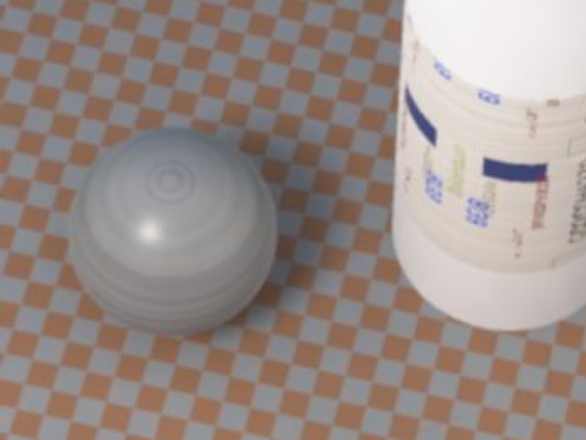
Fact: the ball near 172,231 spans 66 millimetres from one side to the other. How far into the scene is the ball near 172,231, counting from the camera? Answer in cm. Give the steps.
True span = 6.6 cm (as stated)
Opposite edges: (68, 230), (277, 230)
Span in pixels = 277 − 68 = 209 px
Focal length ≈ 3680 px
Depth = focal length × true span ÷ span in pixels = 3680 × 6.6 ÷ 209 = 116.2 cm
